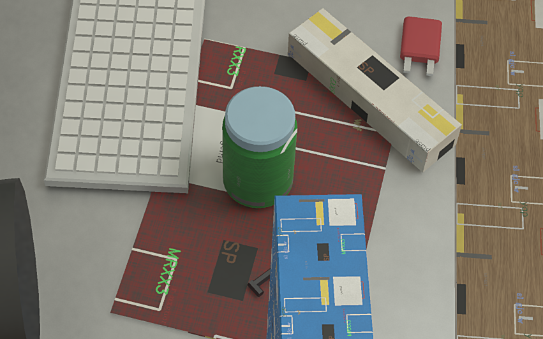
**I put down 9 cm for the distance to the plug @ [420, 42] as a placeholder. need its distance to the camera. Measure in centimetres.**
125 cm

